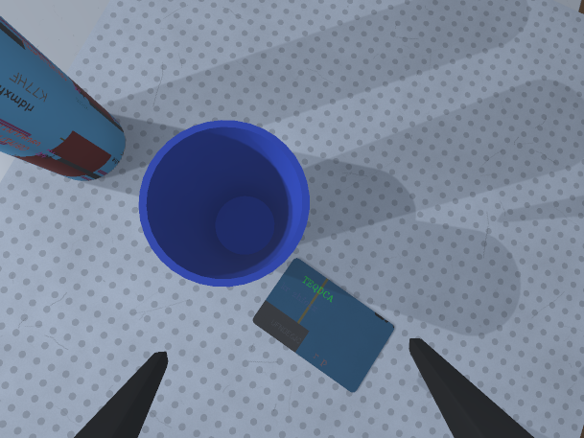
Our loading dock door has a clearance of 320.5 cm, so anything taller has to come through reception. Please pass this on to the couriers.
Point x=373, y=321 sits 22 cm from the camera.
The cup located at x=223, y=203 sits 21.8 cm from the camera.
